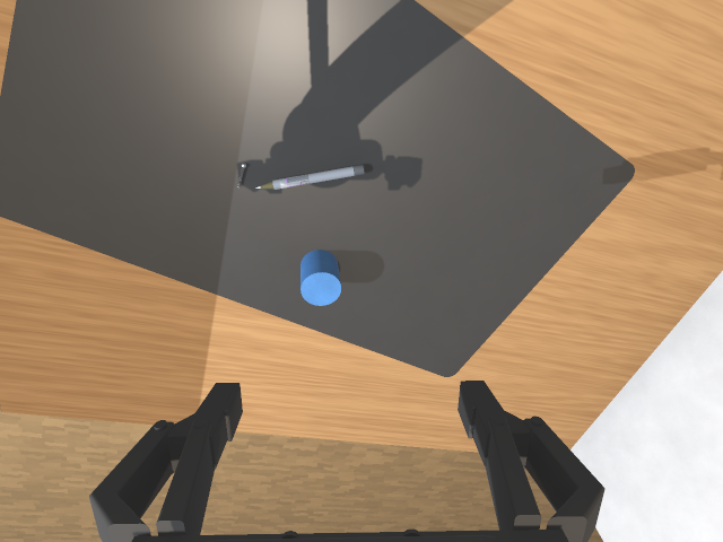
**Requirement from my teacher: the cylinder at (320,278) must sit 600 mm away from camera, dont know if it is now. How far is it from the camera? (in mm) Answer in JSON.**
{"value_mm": 466}

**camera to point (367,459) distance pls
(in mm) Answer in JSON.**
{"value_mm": 2231}

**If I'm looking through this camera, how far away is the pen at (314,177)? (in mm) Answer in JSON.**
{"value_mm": 447}

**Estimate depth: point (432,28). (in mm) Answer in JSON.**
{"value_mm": 395}

